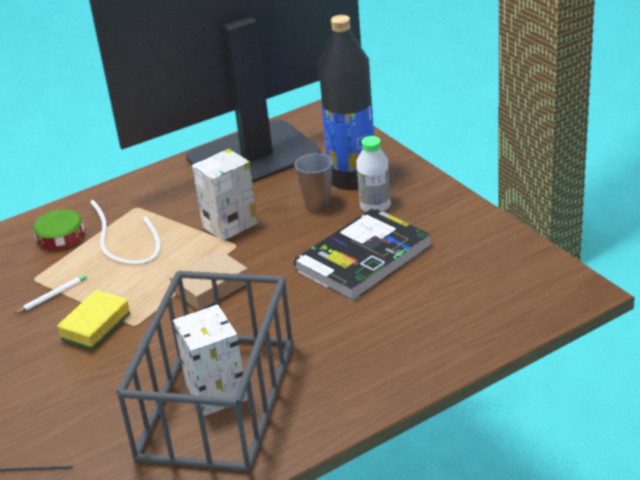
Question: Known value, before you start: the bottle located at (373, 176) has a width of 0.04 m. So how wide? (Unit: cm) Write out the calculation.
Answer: Physical size = 4.0 cm (as stated)
No estimate is needed, so the answer is 4.0 cm.
